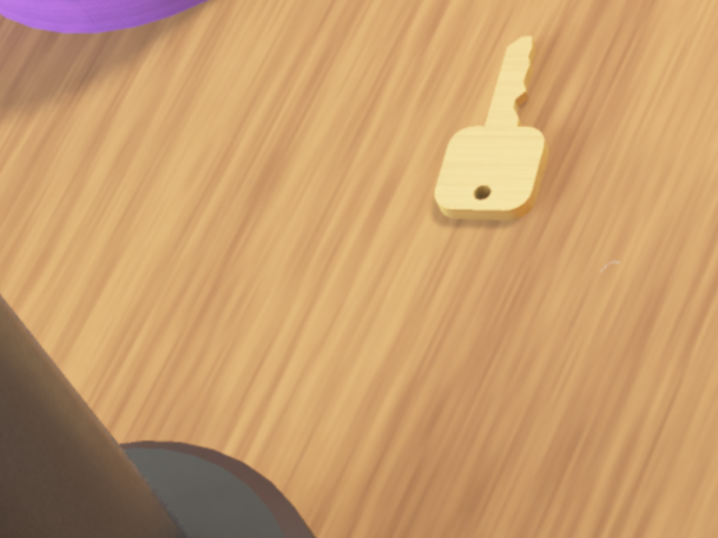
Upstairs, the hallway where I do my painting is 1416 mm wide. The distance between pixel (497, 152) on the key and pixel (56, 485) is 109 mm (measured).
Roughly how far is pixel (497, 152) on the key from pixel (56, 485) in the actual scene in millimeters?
109 mm.
